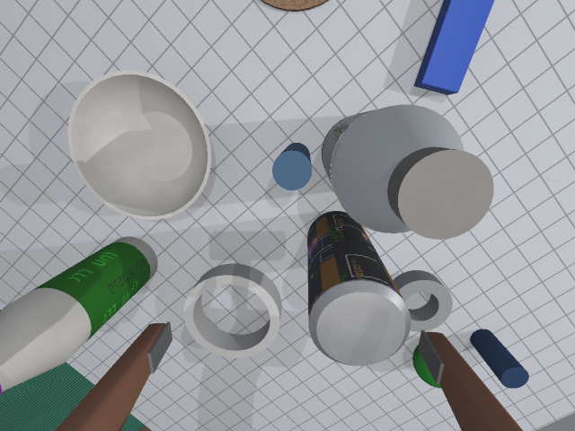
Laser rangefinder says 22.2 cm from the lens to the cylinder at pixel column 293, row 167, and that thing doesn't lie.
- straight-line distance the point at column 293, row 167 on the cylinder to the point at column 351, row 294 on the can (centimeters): 10.2
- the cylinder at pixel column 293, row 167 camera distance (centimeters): 22.2
